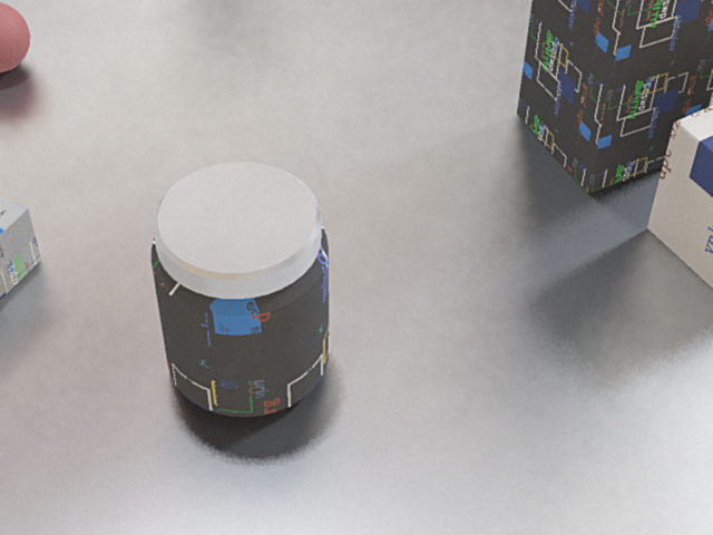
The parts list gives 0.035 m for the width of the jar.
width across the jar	0.035 m
